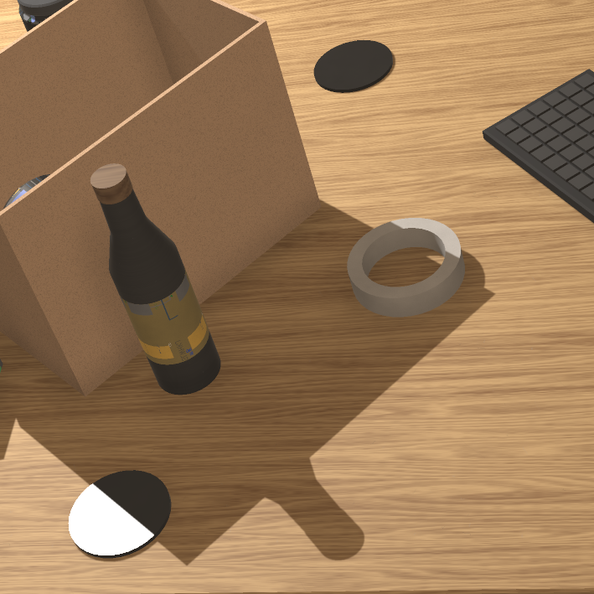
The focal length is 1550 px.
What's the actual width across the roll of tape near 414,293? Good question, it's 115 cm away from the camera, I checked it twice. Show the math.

Distance from the camera = 115.0 cm (given)
Edge pixels: (350, 281), (462, 253)
Apparent size = √((462 - 350)² + (281 - 253)²) = 115 px
True size = distance from the camera × apparent size / focal length = 115.0 × 115 / 1550 = 8.5 cm
